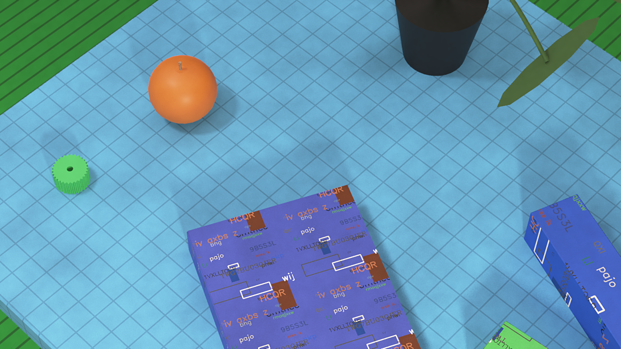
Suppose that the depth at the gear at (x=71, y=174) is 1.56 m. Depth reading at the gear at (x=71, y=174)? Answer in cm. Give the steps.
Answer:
Distance ≈ 156.0 cm (as stated)
So the depth is 156.0 cm.
